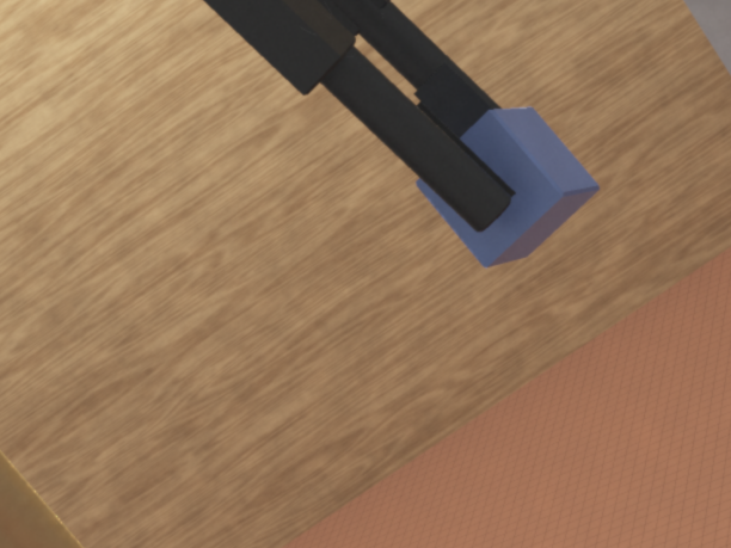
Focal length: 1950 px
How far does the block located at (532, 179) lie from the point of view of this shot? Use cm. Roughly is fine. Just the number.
62
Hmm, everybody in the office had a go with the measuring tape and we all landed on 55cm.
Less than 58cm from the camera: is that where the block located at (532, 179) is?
Yes
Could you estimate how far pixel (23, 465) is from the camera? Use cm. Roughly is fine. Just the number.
328
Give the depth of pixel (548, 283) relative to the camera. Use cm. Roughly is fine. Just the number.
326
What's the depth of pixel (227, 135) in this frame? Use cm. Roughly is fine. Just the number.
313
